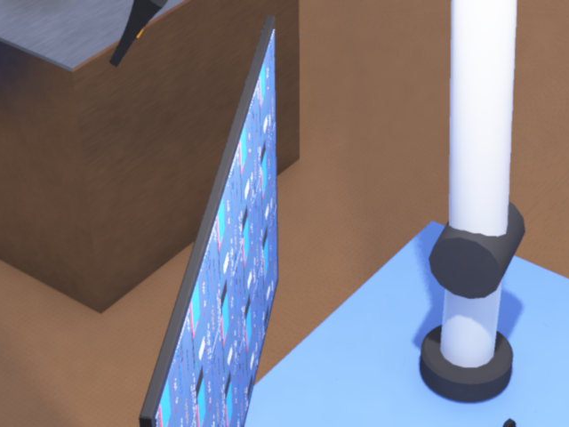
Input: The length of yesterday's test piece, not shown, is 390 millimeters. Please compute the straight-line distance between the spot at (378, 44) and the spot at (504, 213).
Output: 2051 millimeters
